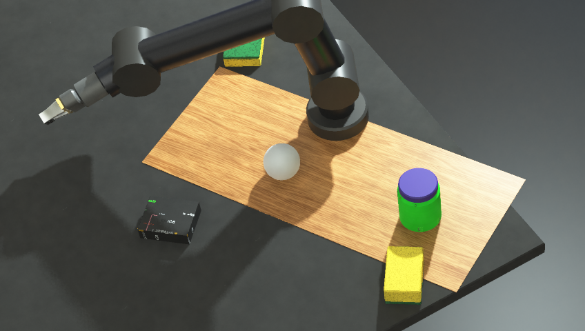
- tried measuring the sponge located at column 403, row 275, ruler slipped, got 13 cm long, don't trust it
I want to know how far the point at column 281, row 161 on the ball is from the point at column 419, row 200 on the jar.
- 27 cm
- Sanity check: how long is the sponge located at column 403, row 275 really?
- 10 cm
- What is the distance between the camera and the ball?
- 253 cm
